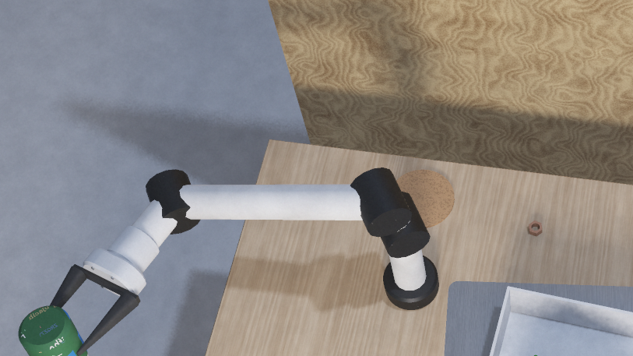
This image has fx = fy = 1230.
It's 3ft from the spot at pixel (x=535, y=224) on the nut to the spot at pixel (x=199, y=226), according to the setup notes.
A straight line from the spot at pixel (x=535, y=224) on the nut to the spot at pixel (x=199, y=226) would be 3ft long.
